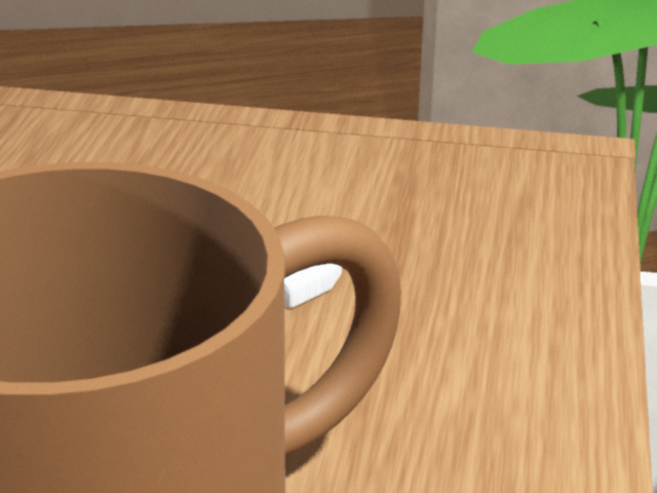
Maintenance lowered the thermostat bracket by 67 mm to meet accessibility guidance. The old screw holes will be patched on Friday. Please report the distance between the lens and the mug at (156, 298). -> 287 mm
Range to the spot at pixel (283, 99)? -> 3221 mm
